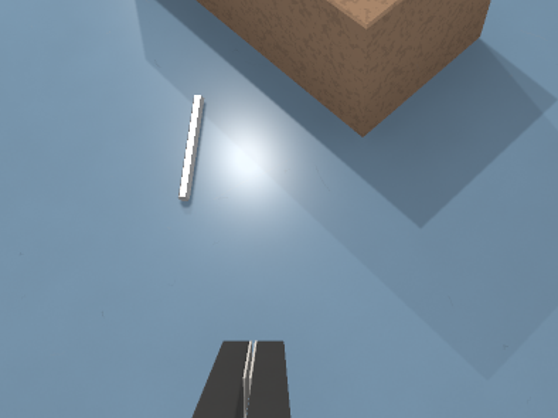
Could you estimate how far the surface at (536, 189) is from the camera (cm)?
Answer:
20.4
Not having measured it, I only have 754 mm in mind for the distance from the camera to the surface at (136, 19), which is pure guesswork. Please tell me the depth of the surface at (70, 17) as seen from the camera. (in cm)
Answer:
27.2
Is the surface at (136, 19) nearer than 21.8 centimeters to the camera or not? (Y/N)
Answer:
N
